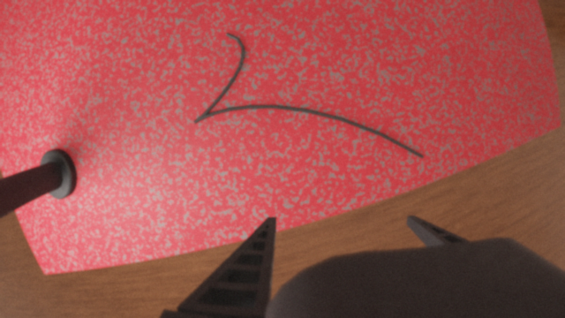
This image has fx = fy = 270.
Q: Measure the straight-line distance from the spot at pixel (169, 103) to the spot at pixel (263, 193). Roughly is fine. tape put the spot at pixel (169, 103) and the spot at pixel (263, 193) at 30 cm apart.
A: 30 cm
